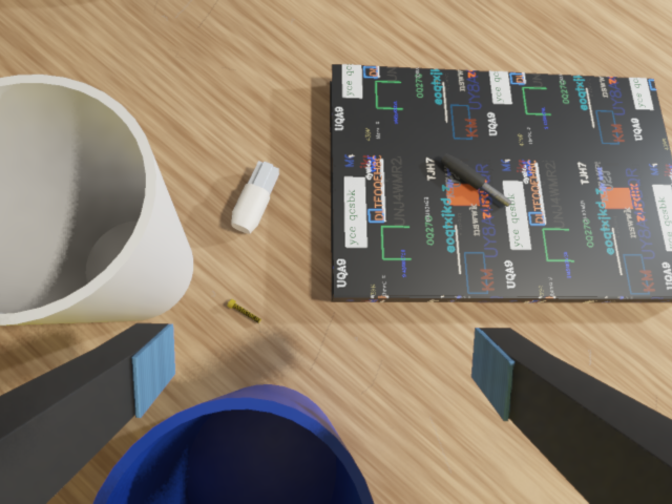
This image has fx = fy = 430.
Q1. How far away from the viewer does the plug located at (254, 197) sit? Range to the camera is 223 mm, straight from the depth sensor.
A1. 223 mm.

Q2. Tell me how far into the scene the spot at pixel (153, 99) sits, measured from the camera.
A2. 249 mm.

